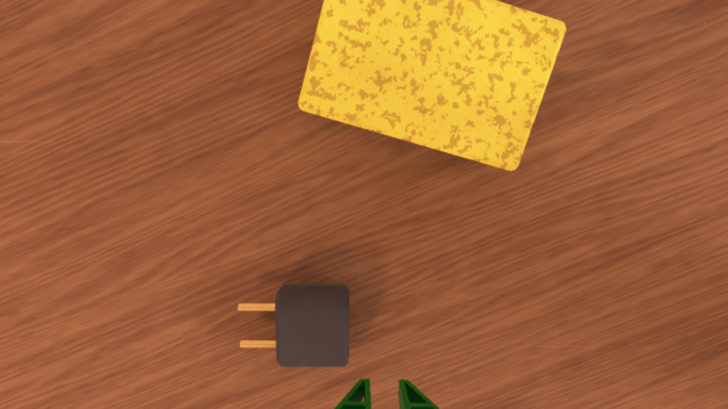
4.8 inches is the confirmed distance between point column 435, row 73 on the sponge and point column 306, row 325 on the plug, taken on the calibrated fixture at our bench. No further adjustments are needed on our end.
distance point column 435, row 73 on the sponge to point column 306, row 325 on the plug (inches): 4.8
